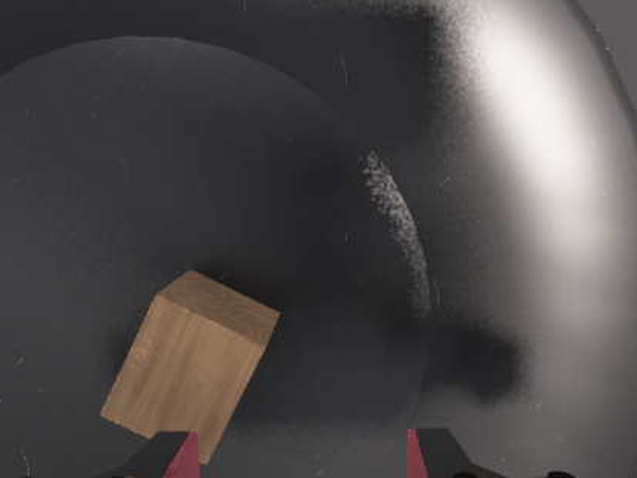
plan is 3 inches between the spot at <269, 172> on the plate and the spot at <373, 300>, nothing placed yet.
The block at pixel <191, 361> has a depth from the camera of 4.4 inches.
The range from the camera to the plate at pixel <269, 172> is 5.1 inches.
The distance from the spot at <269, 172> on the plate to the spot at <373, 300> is 1.7 inches.
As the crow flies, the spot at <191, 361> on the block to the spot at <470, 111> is 3.3 inches.
